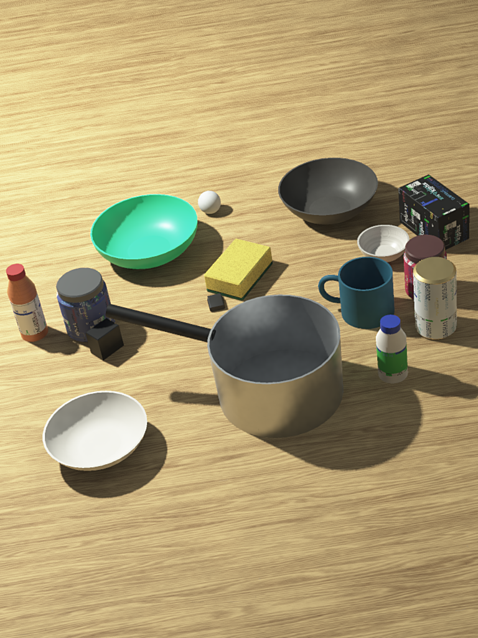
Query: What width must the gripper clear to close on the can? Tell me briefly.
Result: 0.06 meters or so.
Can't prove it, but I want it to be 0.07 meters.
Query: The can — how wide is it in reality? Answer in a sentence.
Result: I'd estimate 0.06 meters.
